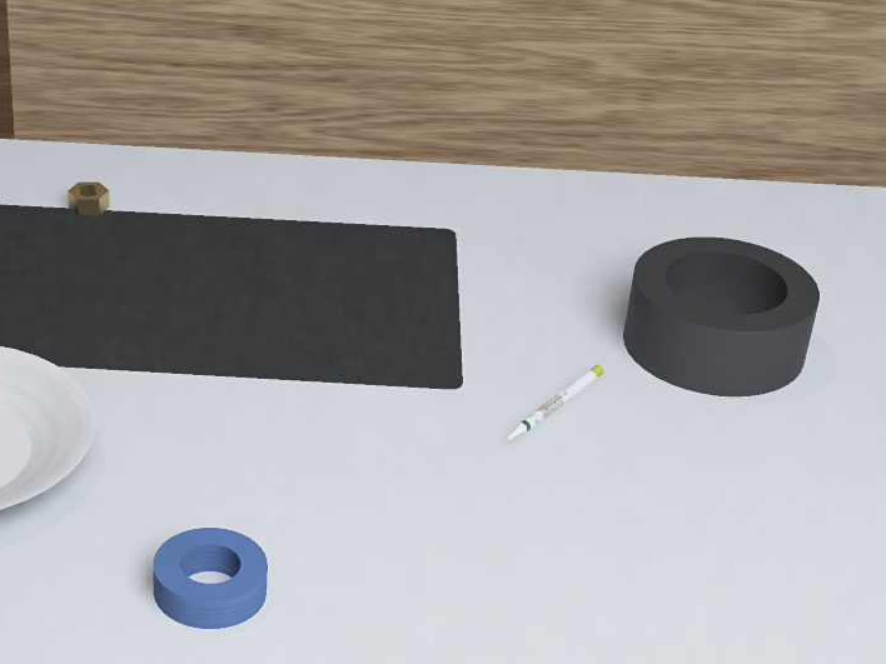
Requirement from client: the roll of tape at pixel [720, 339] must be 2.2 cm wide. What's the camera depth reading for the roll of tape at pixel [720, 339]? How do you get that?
Physical span ≈ 11.2 cm
Endpoints: (628, 300), (811, 332)
Span in the image = √((811 - 628)² + (332 - 300)²) = 186 px
Focal length ≈ 1820 px
Depth = focal length · physical span / span in the image = 1820 · 11.2 / 186 = 109.6 cm
